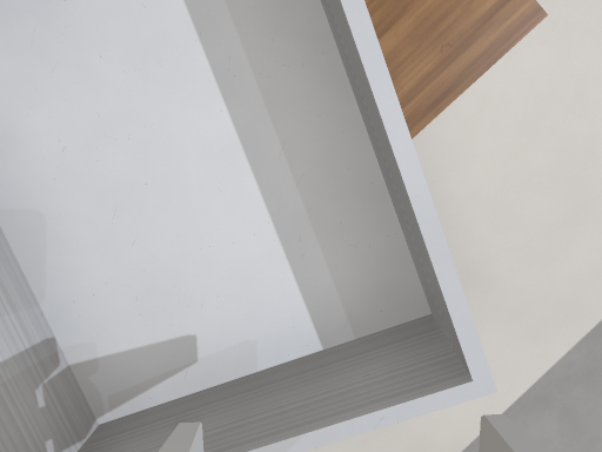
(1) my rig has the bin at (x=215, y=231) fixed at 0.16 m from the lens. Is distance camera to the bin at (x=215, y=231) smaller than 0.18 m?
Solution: Yep.
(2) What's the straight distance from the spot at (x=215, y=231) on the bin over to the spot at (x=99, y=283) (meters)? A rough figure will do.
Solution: 0.05
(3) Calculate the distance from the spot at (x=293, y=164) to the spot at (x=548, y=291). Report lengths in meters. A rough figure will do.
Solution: 0.1
